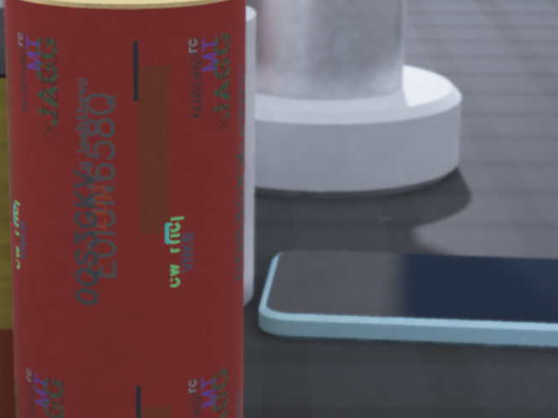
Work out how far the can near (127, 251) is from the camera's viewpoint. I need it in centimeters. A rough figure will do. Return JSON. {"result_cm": 40}
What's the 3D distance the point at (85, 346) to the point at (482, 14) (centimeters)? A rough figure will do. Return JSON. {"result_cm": 79}
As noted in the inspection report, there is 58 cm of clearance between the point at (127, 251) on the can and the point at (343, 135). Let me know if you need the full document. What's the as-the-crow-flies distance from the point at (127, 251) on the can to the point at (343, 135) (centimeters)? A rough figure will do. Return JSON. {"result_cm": 58}
